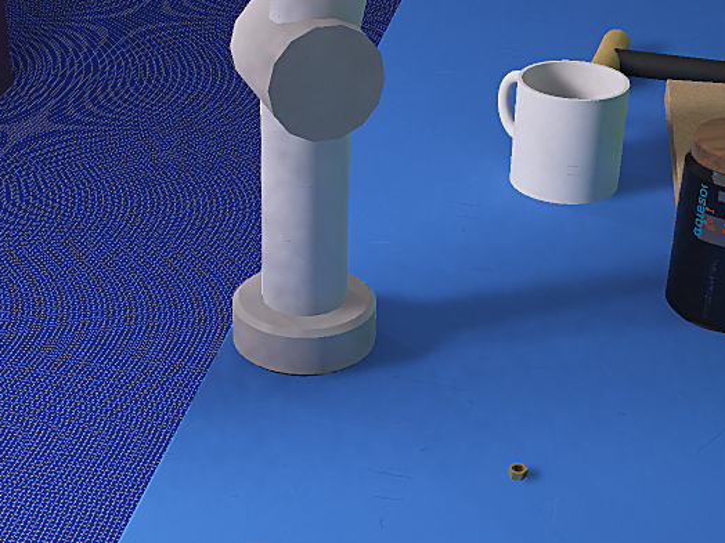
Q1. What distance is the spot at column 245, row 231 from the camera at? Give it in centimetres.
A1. The camera is separated from the spot at column 245, row 231 by 269.9 cm.

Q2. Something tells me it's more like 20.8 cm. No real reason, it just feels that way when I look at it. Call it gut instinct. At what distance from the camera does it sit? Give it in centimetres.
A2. The spot at column 245, row 231 has a depth from the camera of 269.9 cm.

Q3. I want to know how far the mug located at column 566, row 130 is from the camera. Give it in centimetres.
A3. The z-distance from the camera to the mug located at column 566, row 130 is 112 cm.

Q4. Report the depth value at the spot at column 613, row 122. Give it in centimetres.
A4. The depth at the spot at column 613, row 122 is 112.8 cm.

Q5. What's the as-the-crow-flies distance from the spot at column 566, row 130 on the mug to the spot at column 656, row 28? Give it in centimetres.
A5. The straight-line distance between the spot at column 566, row 130 on the mug and the spot at column 656, row 28 is 45.7 cm.

